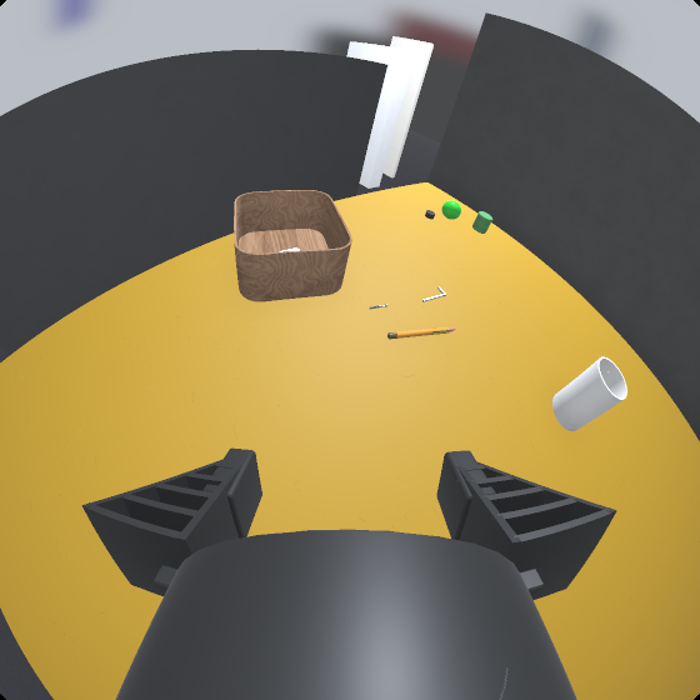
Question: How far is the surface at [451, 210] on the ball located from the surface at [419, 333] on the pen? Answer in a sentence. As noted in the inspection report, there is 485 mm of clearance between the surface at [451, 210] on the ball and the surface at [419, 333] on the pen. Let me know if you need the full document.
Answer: Taking depth into account, the surface at [451, 210] on the ball and the surface at [419, 333] on the pen are 485 mm apart.

